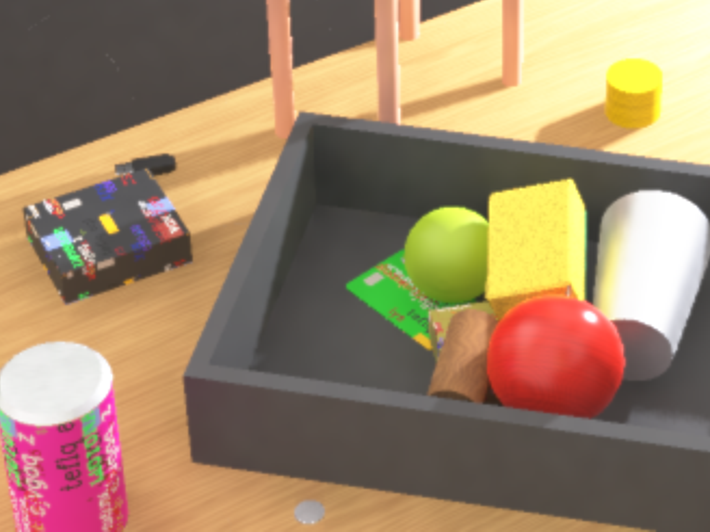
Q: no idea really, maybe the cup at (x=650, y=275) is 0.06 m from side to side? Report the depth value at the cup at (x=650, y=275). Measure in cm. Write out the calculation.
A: Real size ≈ 6.3 cm
Endpoints: (599, 270), (691, 301)
Apparent size = sqrt((691 - 599)^2 + (301 - 270)^2) = 97 px
Focal length ≈ 2380 px
Distance = focal length * real size / apparent size = 2380 * 6.3 / 97 = 154.6 cm
